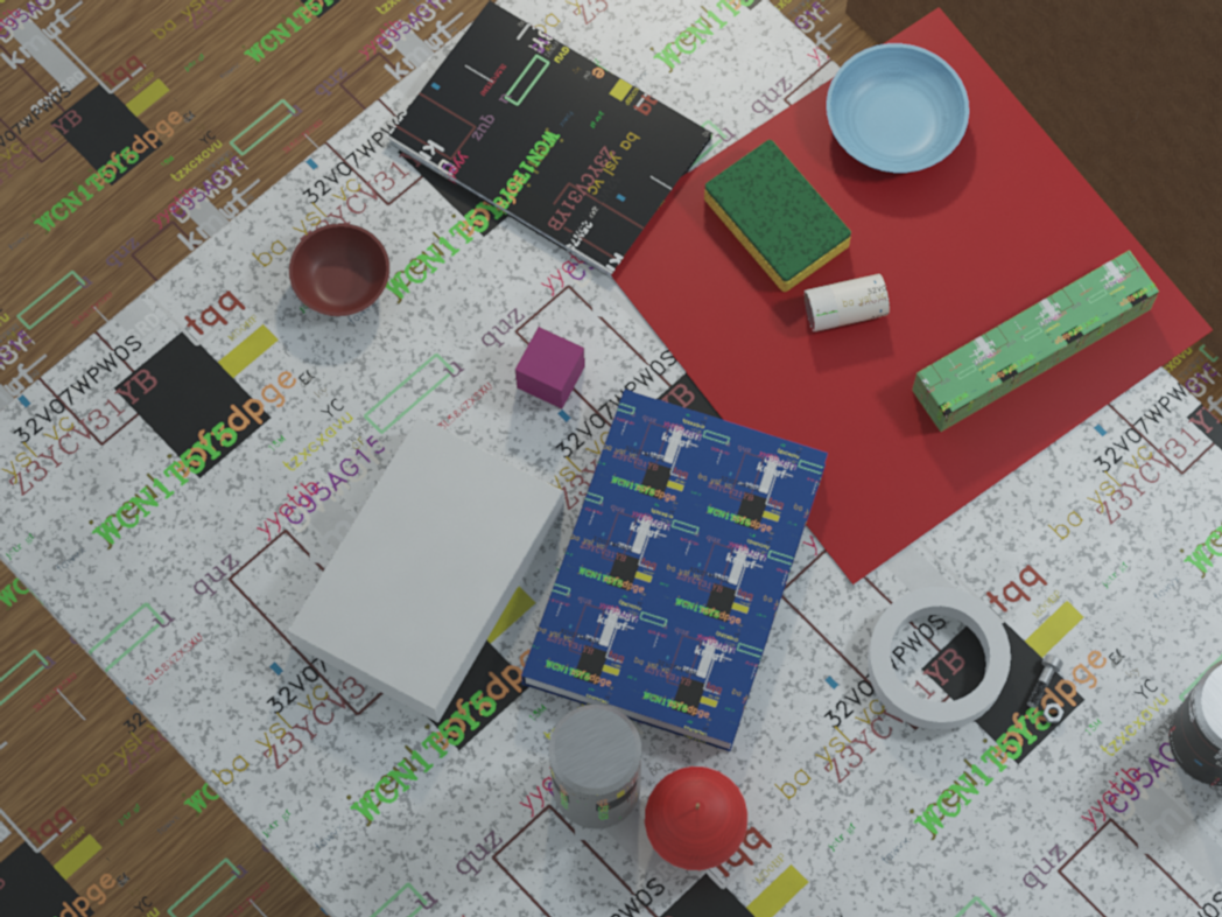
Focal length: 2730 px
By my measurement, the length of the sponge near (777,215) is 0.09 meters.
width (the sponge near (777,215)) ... 0.06 meters
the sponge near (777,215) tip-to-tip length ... 0.09 meters
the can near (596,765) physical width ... 0.05 meters
